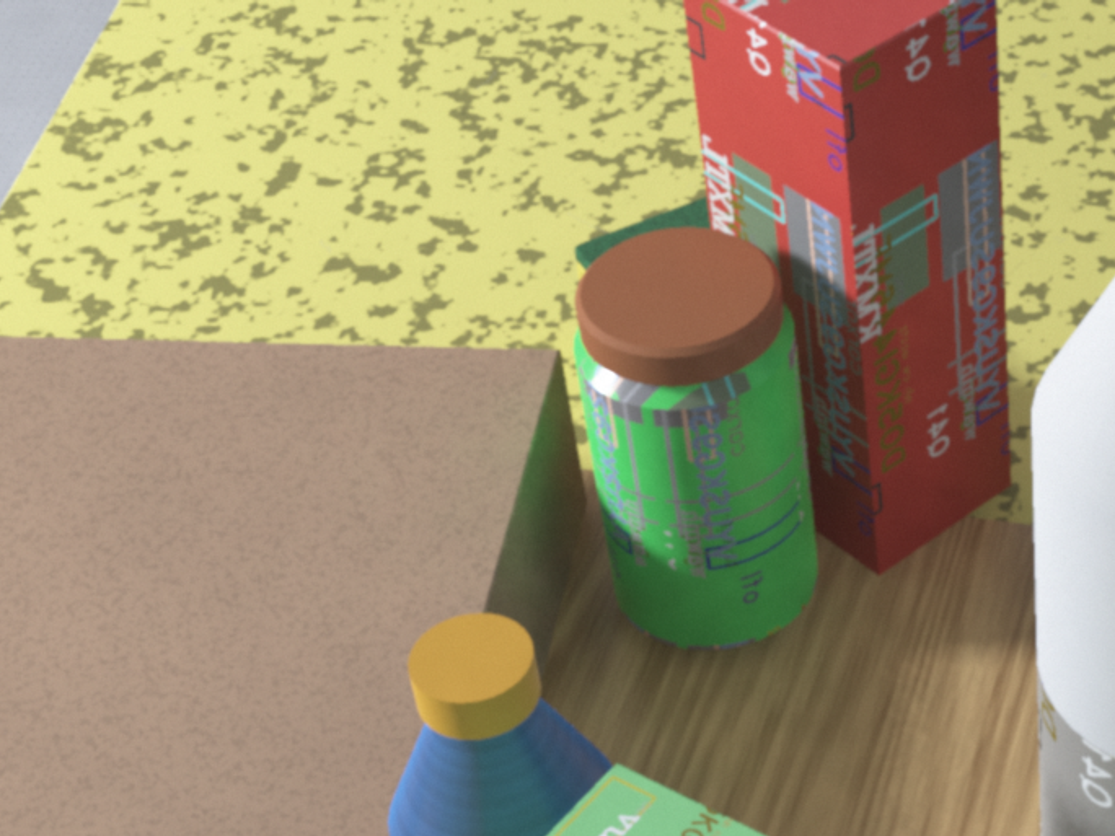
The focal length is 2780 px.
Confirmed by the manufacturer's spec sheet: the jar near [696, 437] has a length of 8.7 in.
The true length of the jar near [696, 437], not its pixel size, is 8.7 in.
